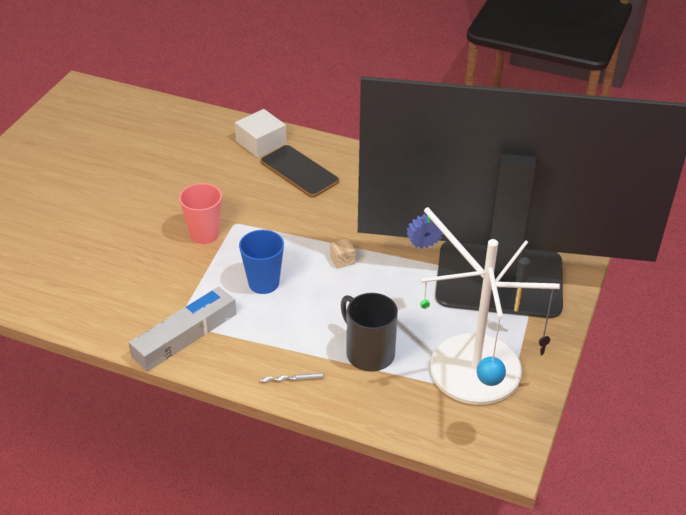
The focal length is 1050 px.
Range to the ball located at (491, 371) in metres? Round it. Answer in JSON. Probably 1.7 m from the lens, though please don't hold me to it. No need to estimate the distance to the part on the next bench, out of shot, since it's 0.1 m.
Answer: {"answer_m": 1.5}
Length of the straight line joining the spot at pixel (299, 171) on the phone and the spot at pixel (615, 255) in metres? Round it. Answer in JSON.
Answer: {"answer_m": 0.6}
